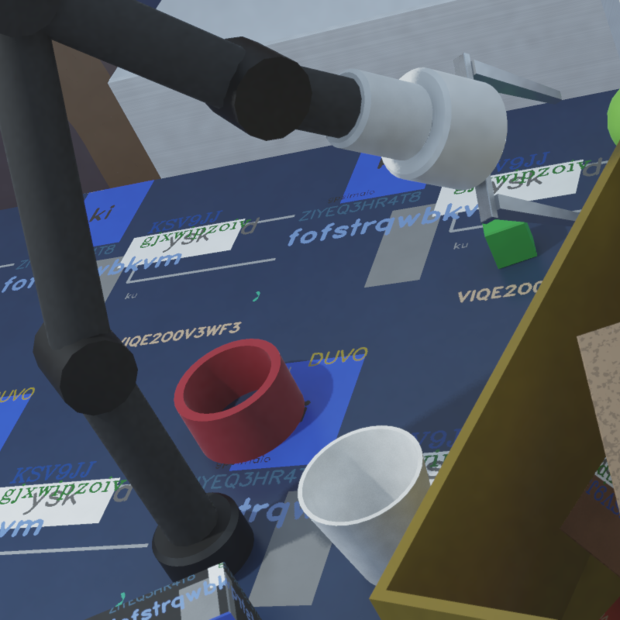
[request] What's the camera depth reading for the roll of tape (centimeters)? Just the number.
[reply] 110.3
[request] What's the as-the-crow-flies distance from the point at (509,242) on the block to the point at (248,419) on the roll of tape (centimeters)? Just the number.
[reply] 25.8
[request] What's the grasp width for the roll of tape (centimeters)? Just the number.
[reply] 8.9
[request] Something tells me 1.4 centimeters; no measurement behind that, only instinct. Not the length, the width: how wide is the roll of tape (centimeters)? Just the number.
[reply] 8.9
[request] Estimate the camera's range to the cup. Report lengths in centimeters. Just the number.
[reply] 99.1
